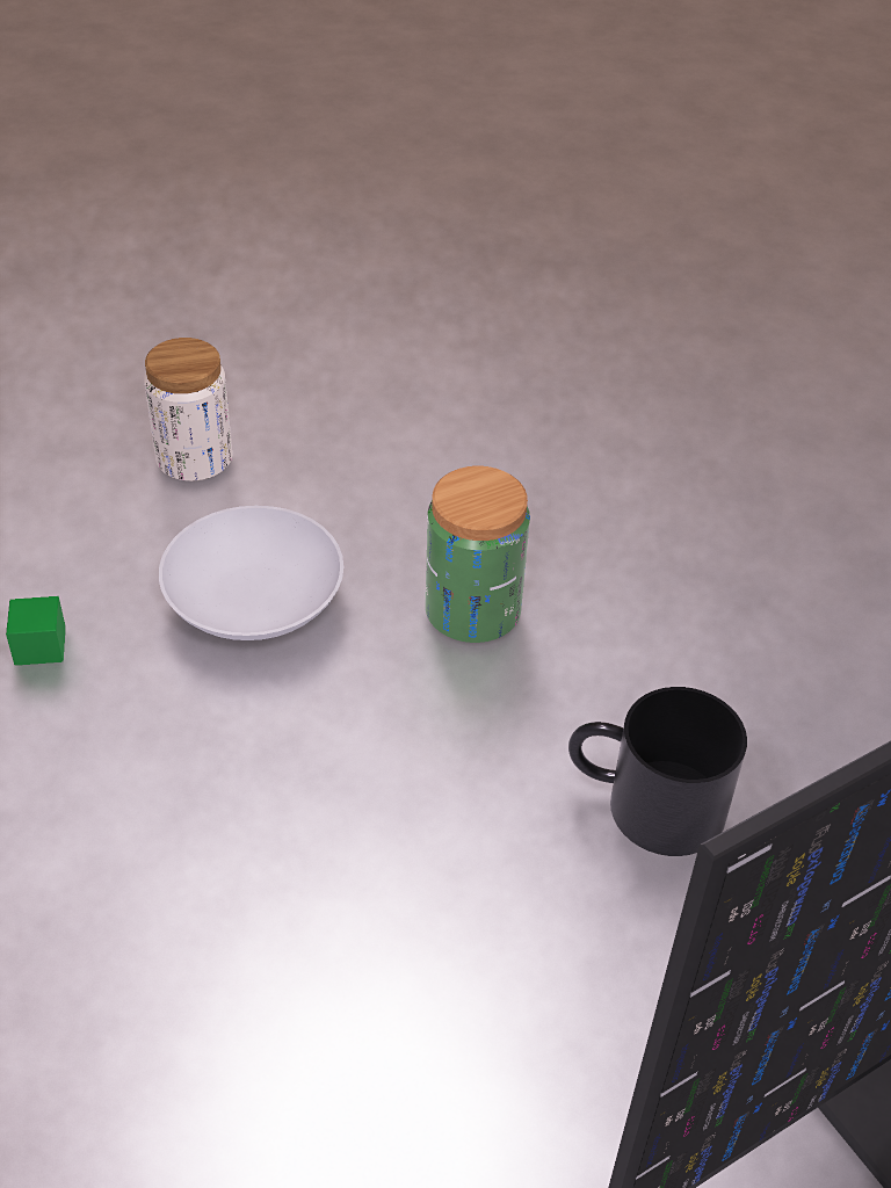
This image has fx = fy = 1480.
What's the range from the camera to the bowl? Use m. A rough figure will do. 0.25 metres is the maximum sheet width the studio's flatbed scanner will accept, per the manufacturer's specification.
1.24

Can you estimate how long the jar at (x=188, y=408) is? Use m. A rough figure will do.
0.13

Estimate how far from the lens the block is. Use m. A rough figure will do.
1.14

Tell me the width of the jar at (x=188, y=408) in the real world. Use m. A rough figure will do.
0.07

